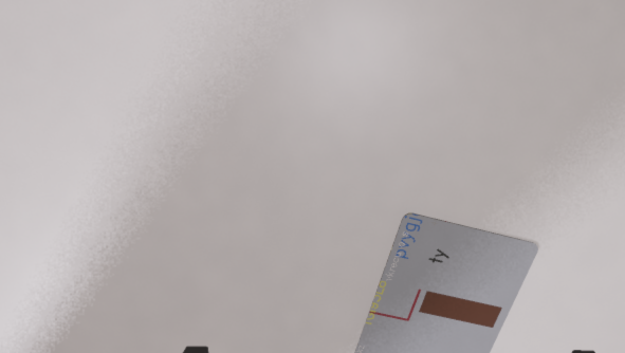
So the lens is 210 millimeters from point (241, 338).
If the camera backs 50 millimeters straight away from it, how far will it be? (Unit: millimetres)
260 millimeters.

